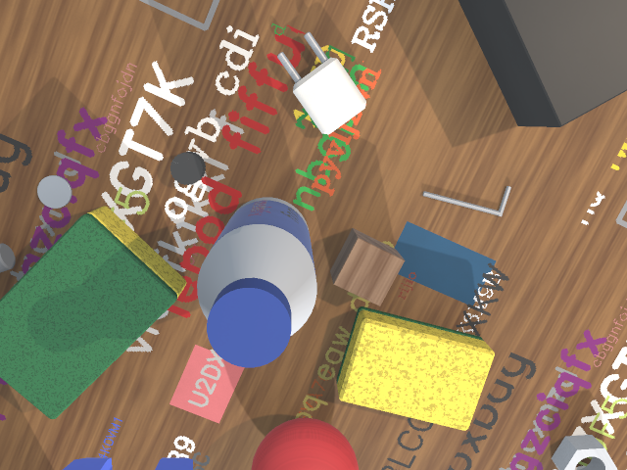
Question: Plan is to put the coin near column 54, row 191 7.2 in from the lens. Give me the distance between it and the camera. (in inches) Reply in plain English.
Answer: Approximately 13.7 in.

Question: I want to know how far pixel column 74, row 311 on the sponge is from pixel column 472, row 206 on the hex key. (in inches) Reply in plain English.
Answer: It's about 9.6 in.

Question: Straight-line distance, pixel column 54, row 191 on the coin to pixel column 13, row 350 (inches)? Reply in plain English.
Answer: About 3.8 in, straight-line.

